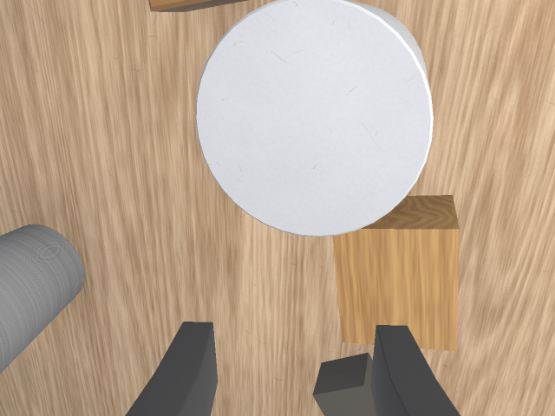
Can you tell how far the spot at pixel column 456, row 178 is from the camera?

About 17.4 centimetres from the camera.

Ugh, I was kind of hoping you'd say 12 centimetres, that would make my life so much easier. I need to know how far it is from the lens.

Roughly 17.4 centimetres.

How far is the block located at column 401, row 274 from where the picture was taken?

Approximately 16 centimetres.

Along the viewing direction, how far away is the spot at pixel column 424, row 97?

It's 10.1 centimetres away.

